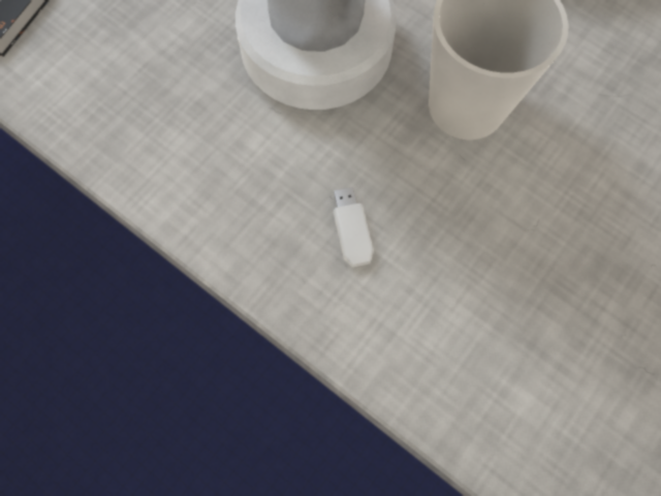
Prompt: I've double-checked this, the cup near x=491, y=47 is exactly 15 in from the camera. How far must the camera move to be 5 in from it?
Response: 10 in

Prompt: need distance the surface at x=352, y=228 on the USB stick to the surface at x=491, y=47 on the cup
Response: about 5.5 in

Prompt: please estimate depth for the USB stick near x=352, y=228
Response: about 14.3 in

